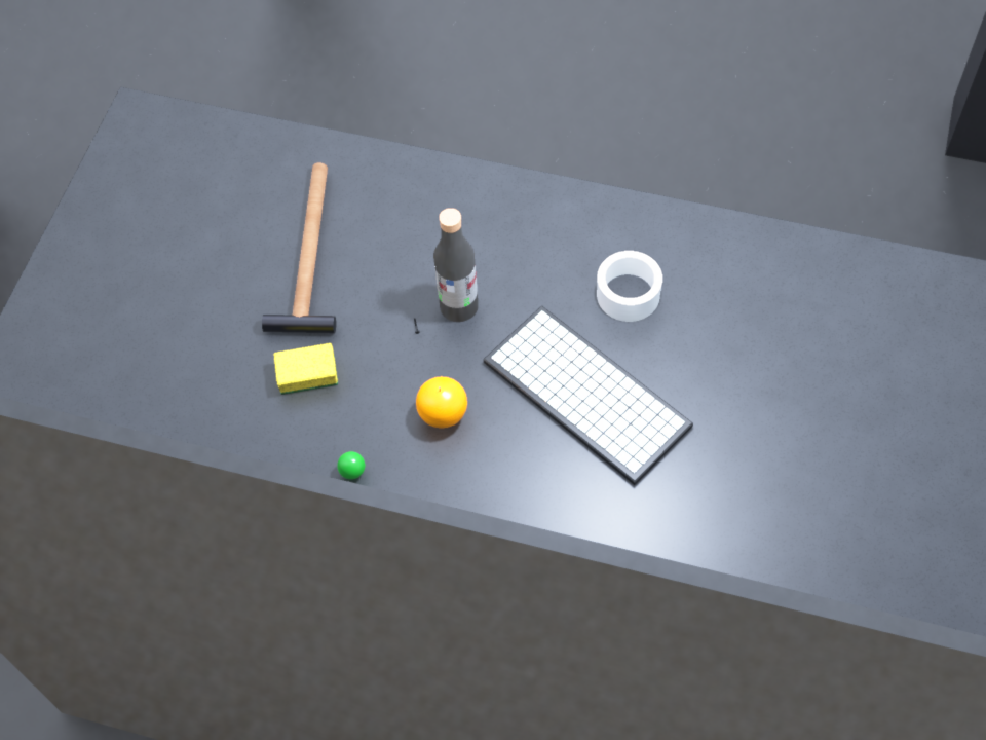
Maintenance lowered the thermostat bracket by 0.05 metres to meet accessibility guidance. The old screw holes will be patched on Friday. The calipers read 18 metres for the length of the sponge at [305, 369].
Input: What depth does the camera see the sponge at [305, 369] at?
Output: 2.12 metres or so.
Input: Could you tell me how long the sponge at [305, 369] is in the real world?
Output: About 0.09 metres, going by the photo. Is 18 metres a typo?
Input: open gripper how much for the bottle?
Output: 0.06 metres or so.
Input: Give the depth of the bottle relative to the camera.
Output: I'd say 2.07 metres.
